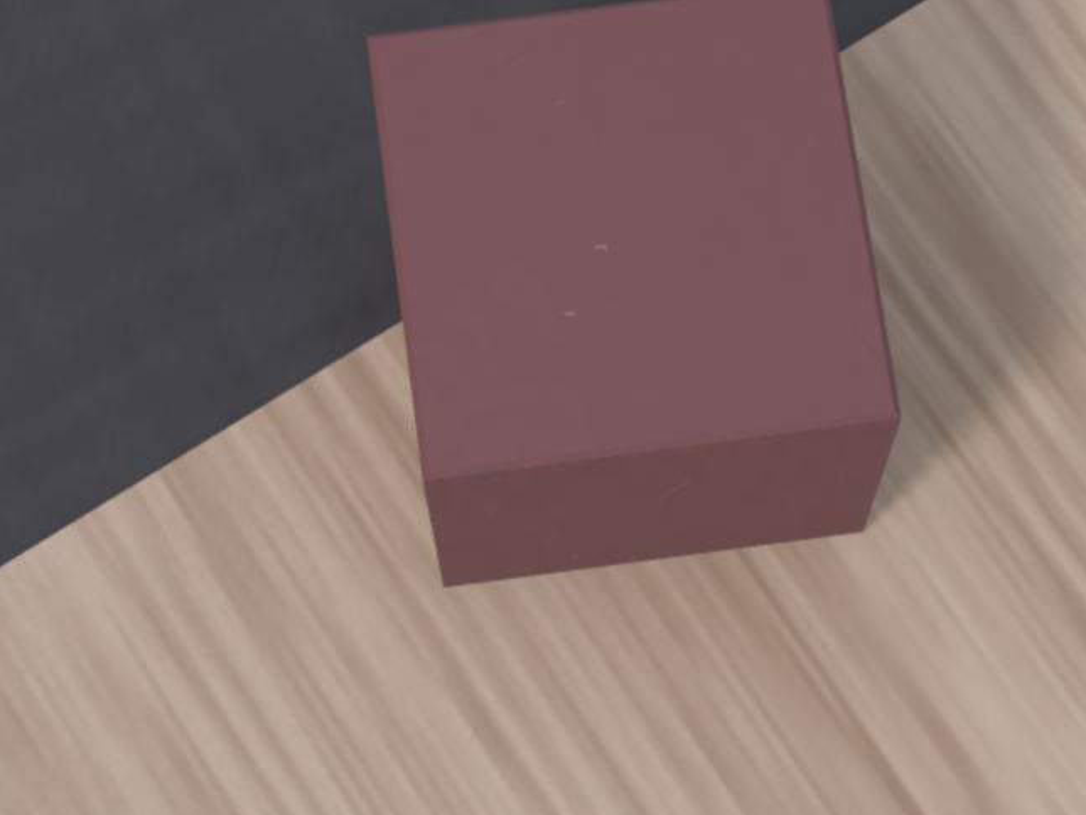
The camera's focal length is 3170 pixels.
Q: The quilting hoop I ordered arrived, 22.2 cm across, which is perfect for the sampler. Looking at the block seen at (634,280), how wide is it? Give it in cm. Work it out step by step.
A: Depth: about 27.1 cm
Edges: (402, 312), (872, 250)
Apparent size = sqrt((872 - 402)^2 + (312 - 250)^2) = 474 px
Actual size = depth * apparent size / focal length = 27.1 * 474 / 3170 = 4.1 cm
